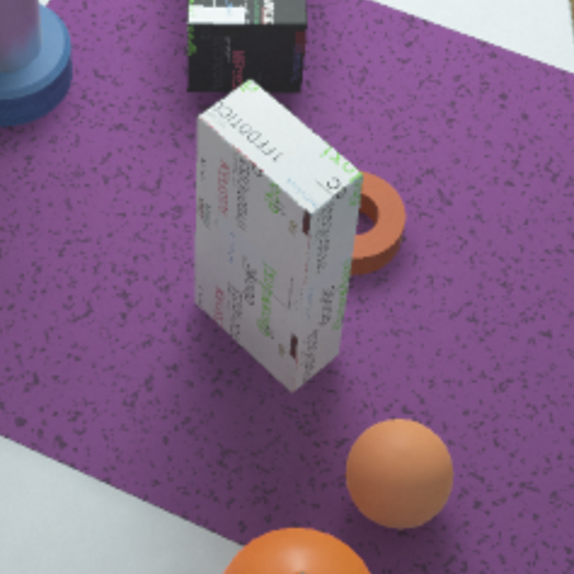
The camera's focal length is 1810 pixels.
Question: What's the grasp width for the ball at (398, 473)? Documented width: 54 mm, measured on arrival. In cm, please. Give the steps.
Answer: True size ~ 5.4 cm (your figure)
No estimate is needed, so the answer is 5.4 cm.
